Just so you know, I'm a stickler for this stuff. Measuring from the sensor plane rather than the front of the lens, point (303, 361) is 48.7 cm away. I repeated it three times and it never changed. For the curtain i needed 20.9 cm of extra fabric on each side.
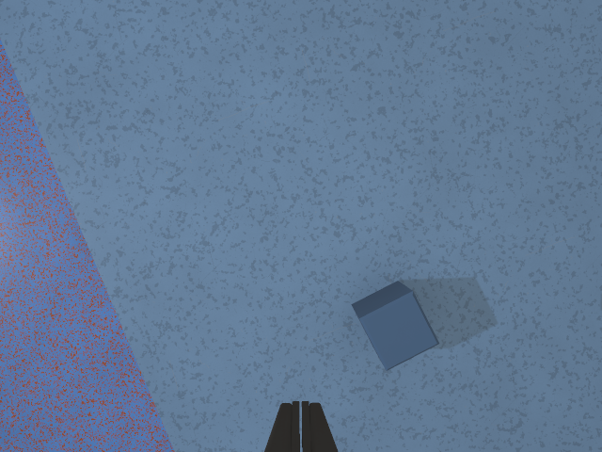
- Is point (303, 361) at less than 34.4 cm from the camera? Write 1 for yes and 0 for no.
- 0
